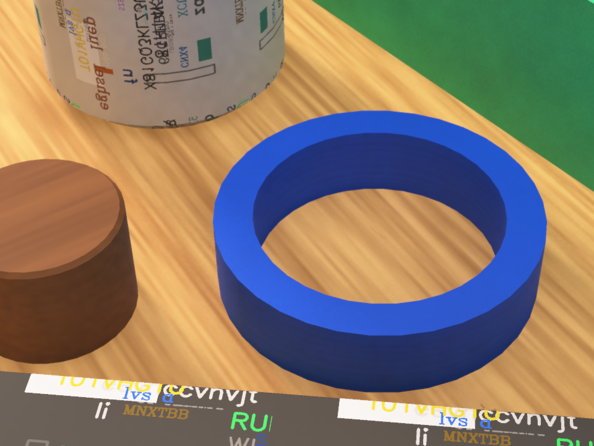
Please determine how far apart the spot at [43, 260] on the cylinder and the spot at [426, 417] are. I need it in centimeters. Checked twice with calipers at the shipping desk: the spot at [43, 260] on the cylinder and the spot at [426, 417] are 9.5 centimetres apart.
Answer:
9.5 centimetres
